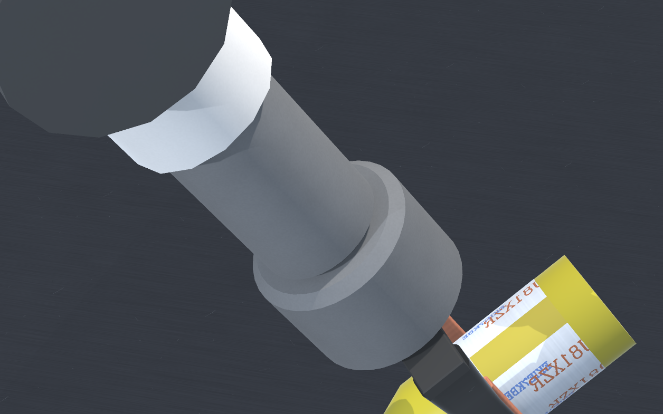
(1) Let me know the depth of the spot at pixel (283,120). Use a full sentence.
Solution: In camera coordinates, the spot at pixel (283,120) has a depth of 0.585 m.
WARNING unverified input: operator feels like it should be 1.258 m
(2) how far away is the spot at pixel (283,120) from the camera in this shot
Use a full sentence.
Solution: Relative to the camera, the spot at pixel (283,120) sits at a depth of 0.585 m.
